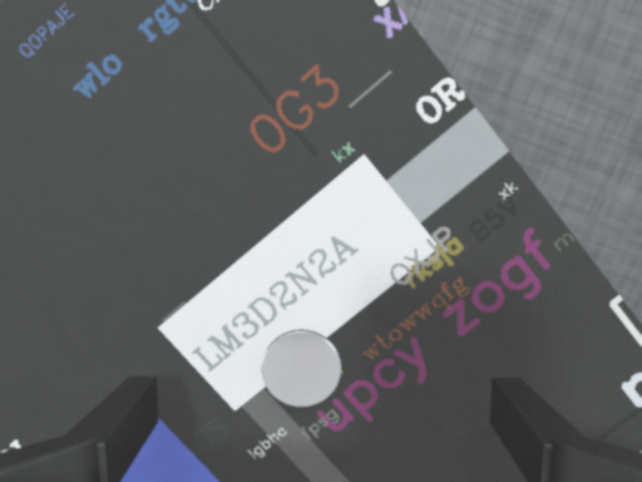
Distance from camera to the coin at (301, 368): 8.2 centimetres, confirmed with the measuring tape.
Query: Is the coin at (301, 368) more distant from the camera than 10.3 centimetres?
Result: No
